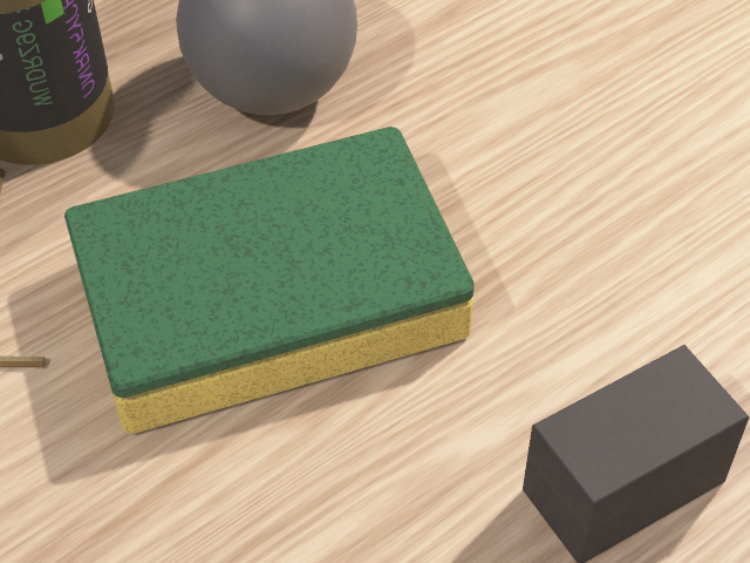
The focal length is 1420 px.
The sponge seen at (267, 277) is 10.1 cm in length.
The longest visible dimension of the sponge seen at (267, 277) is 10.1 cm.
